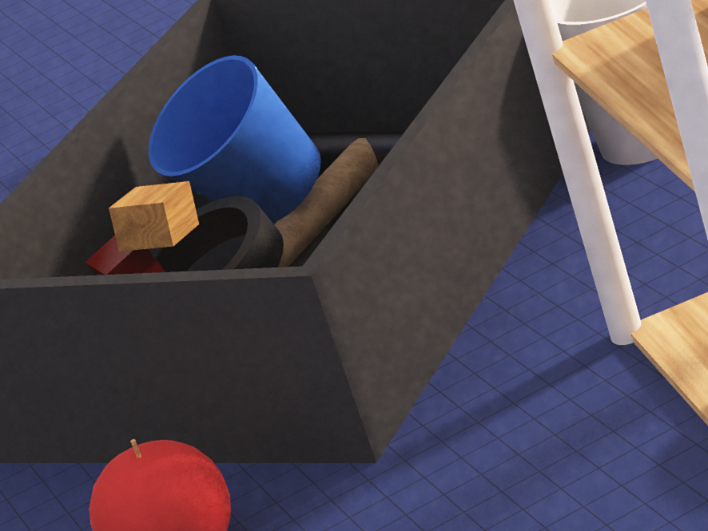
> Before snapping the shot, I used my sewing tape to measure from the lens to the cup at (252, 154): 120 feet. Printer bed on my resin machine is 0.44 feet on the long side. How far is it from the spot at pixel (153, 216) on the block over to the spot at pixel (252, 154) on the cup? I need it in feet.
Approximately 0.4 feet
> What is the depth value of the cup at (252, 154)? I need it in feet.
About 5 feet, going by the photo. Is 120 feet a typo?
